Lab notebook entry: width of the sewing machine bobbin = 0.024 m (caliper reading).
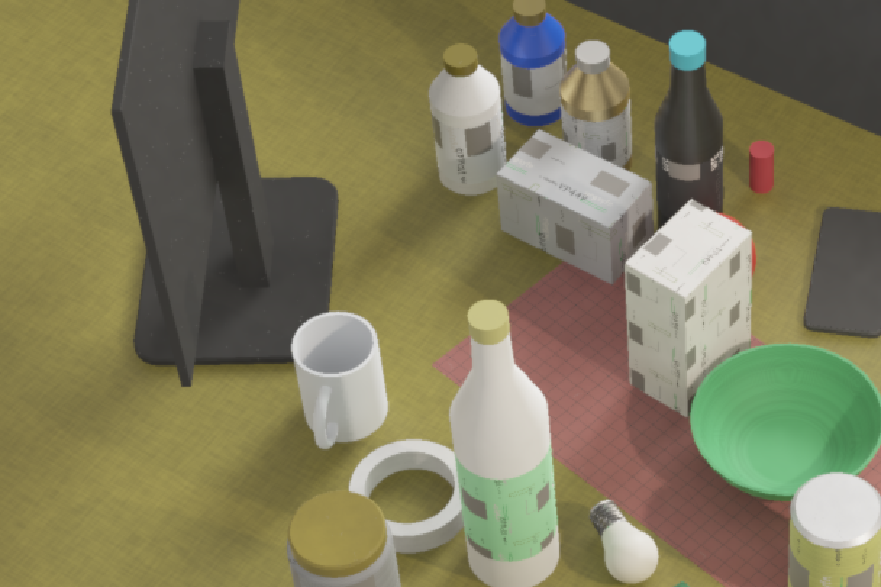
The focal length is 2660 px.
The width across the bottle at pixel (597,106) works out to 0.06 m.
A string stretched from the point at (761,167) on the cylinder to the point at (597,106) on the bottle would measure 0.16 m.
